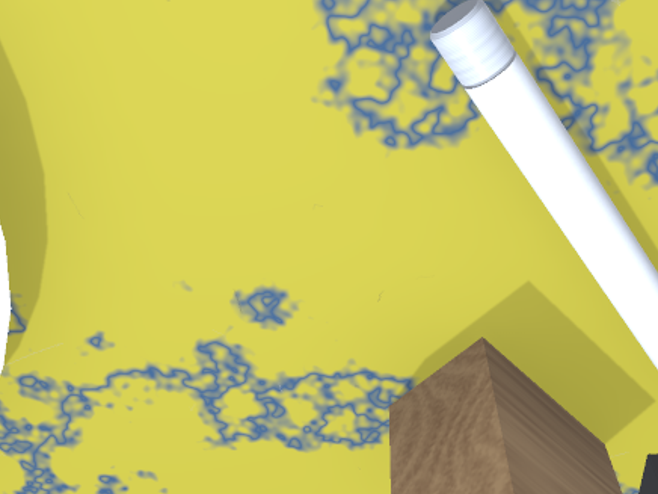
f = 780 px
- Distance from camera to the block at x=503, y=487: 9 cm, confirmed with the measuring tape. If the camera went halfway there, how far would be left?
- That would be 4.5 cm.
